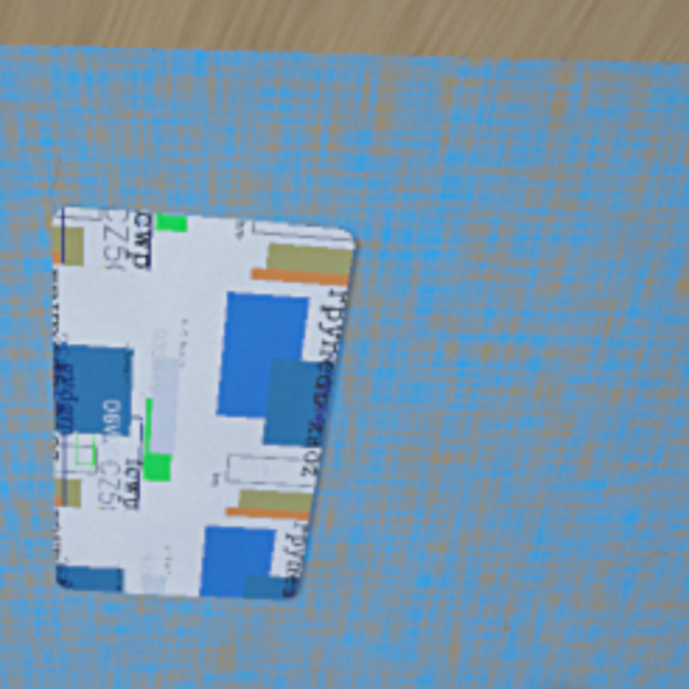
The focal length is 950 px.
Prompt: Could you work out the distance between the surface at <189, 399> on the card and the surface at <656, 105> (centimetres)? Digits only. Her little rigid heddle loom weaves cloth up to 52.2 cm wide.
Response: 9.7

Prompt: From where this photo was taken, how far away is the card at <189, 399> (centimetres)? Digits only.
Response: 18.6

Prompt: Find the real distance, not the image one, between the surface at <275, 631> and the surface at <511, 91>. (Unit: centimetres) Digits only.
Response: 12.4

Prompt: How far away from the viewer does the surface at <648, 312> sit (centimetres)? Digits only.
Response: 19.3

